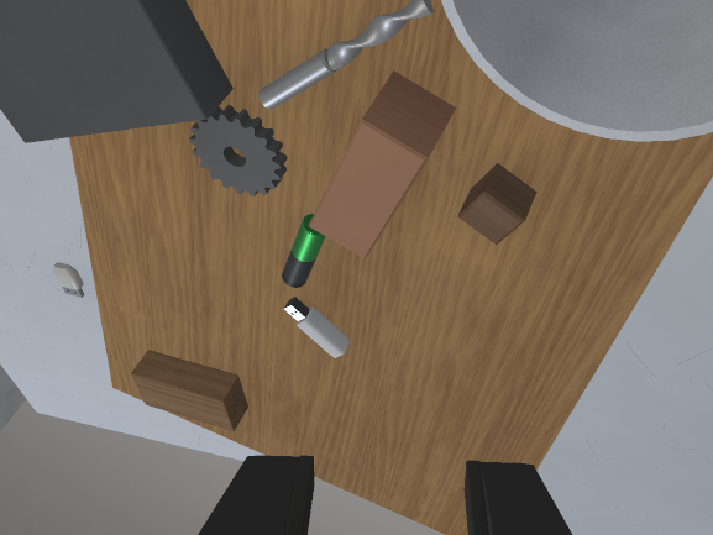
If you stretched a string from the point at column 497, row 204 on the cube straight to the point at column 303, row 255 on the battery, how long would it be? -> 12.7 cm
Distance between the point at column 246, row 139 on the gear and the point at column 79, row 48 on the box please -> 8.5 cm
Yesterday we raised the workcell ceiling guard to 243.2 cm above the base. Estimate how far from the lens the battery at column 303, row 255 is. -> 47 cm
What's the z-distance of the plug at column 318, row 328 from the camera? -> 51.9 cm
